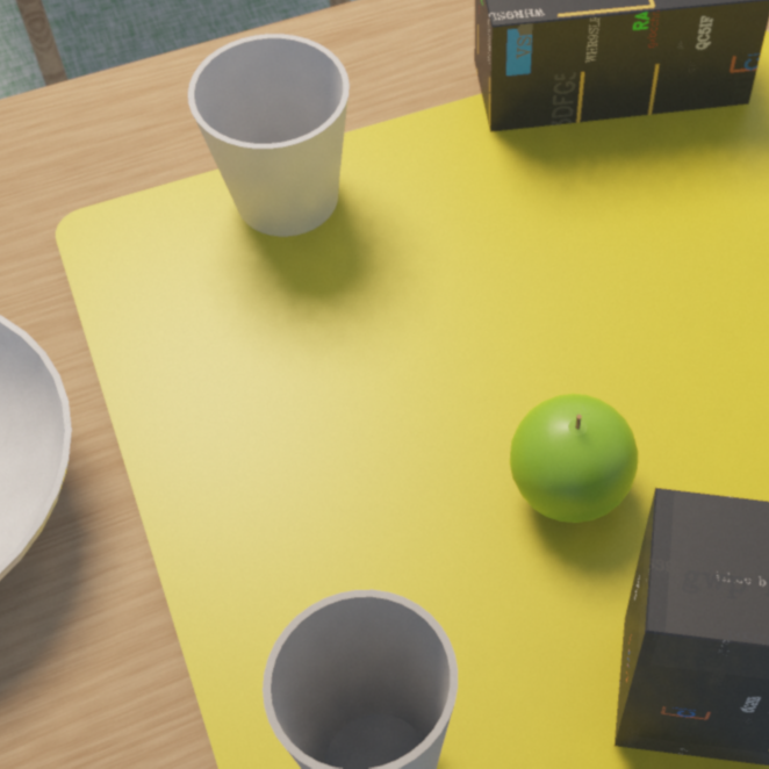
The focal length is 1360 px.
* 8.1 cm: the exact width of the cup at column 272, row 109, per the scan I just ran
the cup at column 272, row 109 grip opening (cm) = 8.1
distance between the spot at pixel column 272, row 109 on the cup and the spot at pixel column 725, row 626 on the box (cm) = 43.1
